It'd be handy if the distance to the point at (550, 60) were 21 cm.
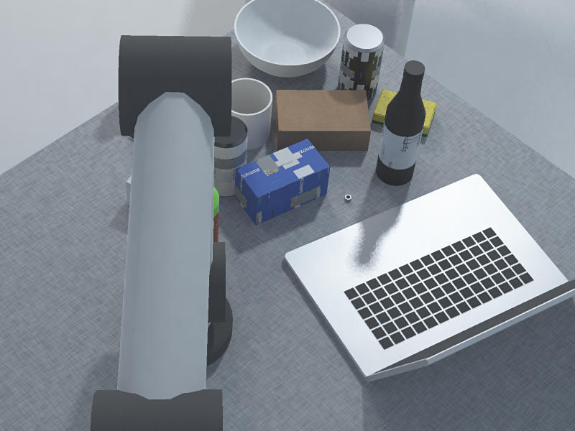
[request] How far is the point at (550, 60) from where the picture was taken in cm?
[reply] 304.2
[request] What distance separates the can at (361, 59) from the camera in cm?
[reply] 191.7
